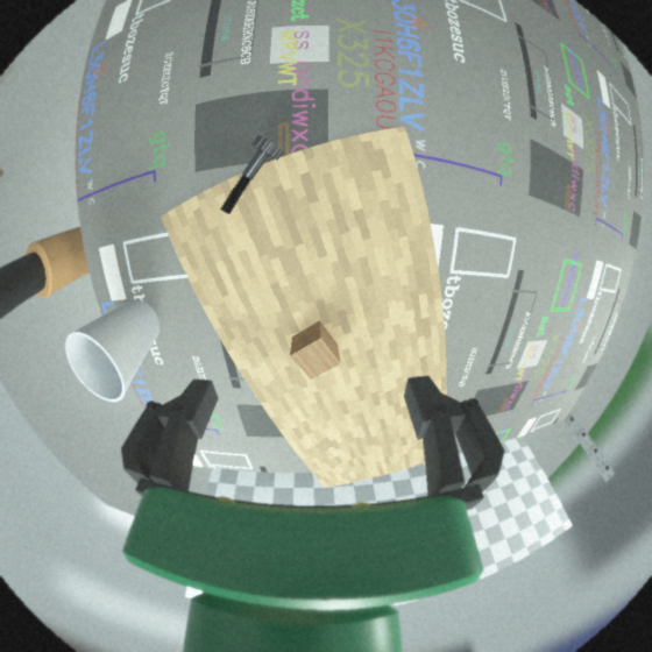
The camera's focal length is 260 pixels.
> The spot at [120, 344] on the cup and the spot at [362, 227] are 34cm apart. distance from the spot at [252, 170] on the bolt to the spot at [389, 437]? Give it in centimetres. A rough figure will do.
54cm
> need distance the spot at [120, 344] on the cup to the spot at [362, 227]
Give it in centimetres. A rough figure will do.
34cm
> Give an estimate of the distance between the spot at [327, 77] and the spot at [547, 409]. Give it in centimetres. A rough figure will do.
95cm
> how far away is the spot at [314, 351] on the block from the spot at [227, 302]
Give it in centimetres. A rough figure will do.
14cm
